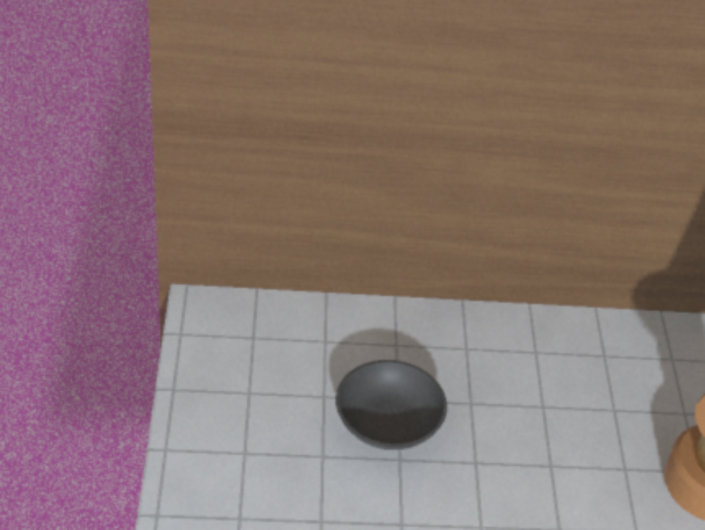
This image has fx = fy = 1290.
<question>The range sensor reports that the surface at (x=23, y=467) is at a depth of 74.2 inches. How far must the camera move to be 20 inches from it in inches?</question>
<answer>That comes to 54.2 inches.</answer>
